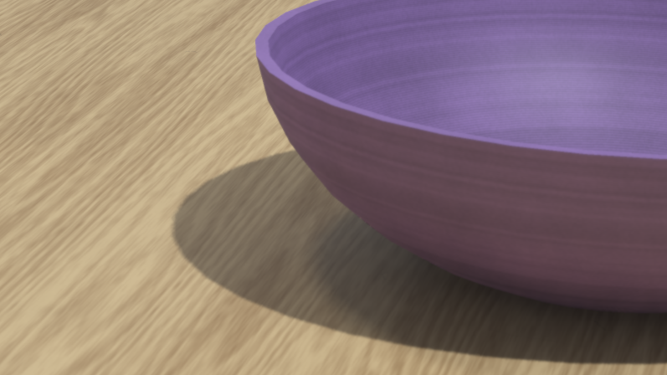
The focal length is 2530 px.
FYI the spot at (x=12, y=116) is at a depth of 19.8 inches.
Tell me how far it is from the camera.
19.8 inches
